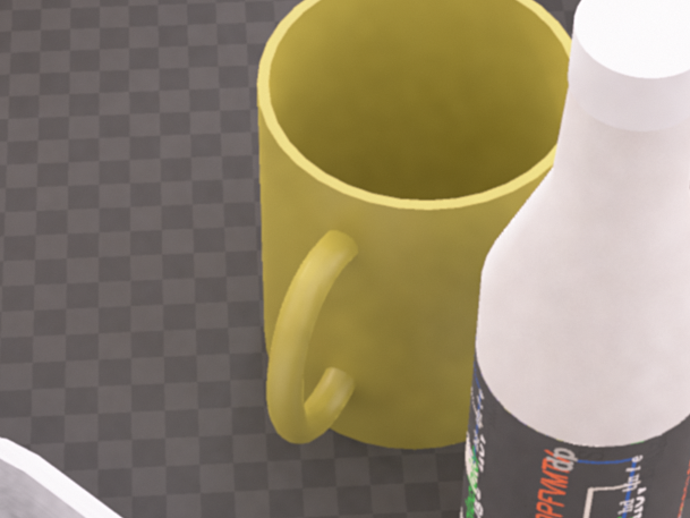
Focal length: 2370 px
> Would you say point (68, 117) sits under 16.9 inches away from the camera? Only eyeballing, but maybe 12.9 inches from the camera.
no
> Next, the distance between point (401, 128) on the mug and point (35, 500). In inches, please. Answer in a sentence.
I'd say 6.3 inches.
